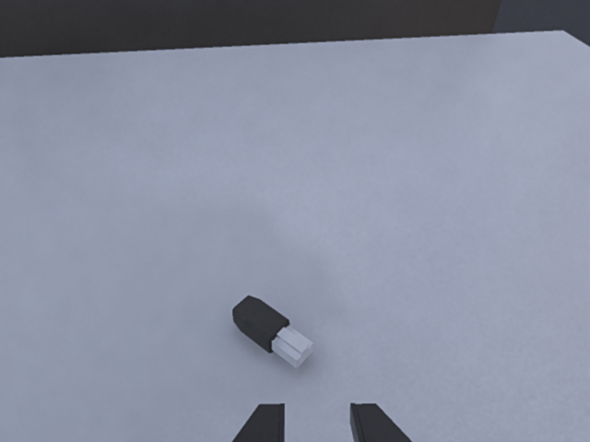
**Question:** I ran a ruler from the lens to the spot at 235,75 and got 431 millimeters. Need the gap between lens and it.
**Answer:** The spot at 235,75 has a depth from the camera of 431 millimeters.

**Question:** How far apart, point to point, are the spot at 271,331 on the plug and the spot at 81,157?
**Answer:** Measured in 3D, the distance from the spot at 271,331 on the plug to the spot at 81,157 is 208 millimeters.

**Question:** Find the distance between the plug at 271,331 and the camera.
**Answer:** Seen from the camera, the plug at 271,331 lies at a depth of 208 millimeters.

